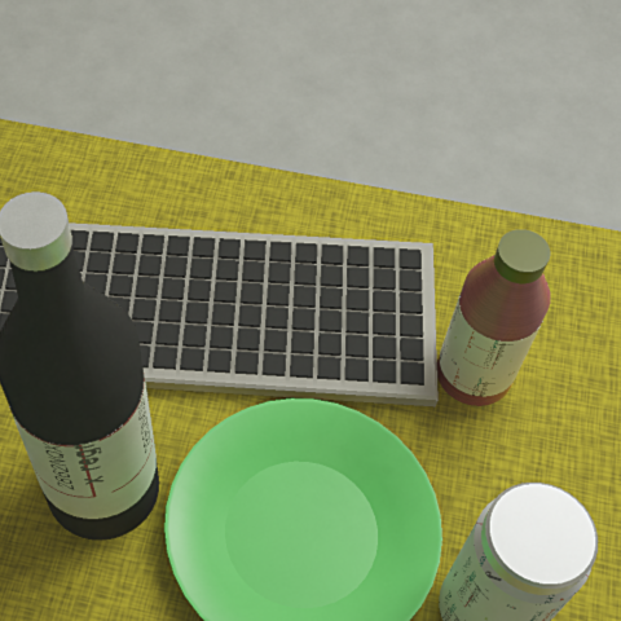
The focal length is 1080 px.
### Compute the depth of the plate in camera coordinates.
Estimated at 70.5 cm.

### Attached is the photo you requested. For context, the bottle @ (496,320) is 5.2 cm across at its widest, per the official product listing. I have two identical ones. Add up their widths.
That would be 10.4 cm.

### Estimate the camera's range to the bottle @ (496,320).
That's 66.3 cm.

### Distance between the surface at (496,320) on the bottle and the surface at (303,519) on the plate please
I get 18 cm.

